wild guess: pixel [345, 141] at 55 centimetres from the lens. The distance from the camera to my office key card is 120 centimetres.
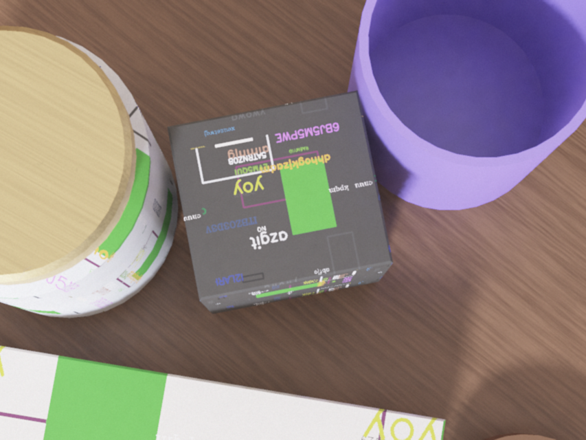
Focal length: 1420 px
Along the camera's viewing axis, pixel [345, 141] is 48 centimetres out.
